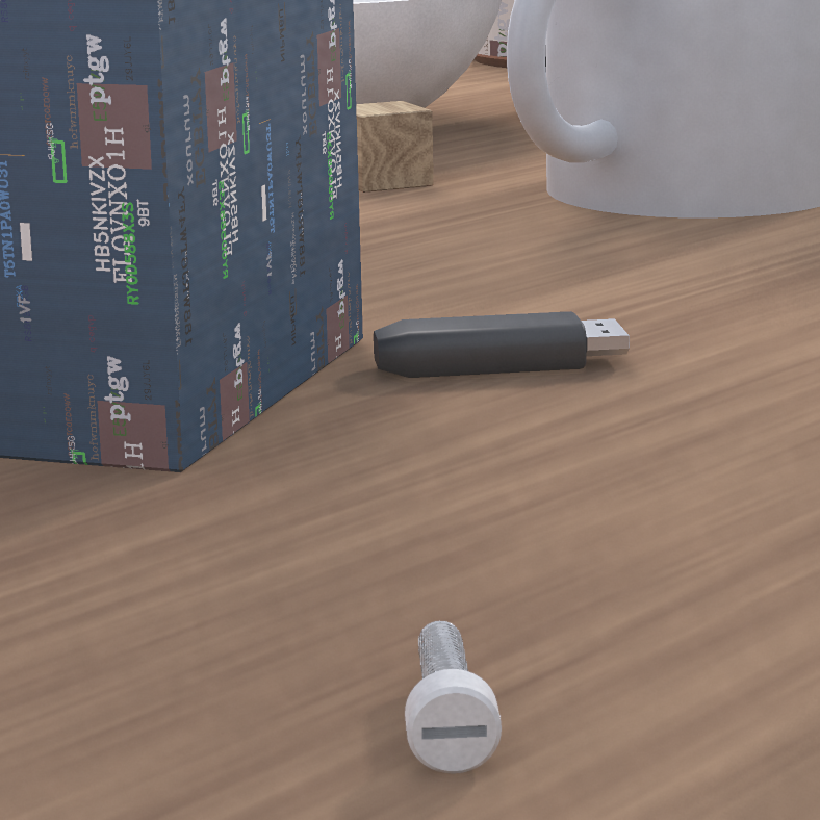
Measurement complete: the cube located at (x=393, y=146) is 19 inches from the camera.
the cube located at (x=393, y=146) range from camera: 19 inches
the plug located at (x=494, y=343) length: 1.6 inches
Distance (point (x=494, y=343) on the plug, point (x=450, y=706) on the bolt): 5.4 inches
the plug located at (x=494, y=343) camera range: 13.1 inches
